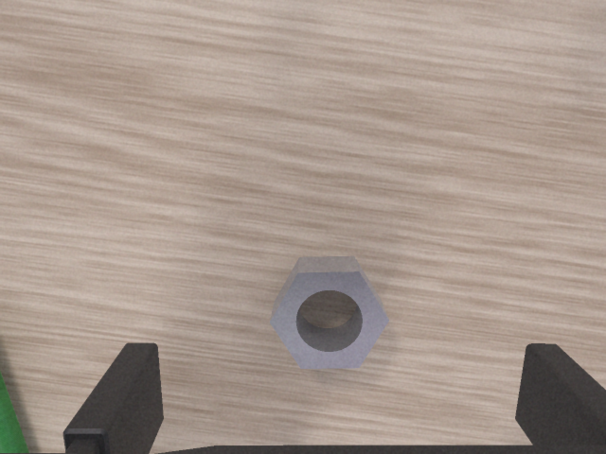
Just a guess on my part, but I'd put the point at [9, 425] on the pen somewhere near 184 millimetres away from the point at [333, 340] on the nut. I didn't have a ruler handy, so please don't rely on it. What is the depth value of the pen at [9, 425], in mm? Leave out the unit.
163
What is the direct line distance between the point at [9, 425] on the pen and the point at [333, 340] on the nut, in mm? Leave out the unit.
120
